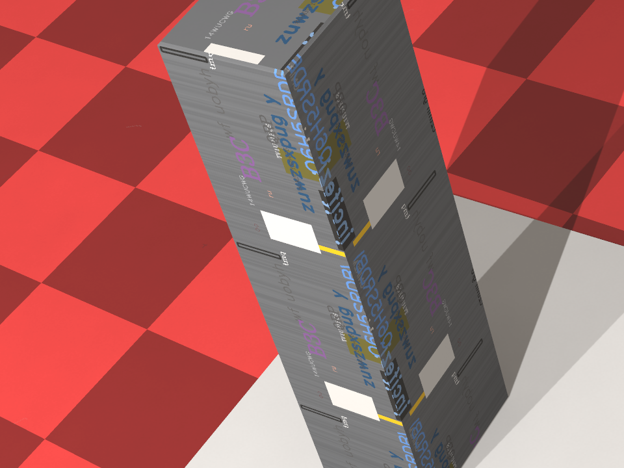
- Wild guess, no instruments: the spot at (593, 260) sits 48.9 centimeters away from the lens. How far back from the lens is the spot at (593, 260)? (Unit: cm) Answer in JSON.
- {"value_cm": 61.4}
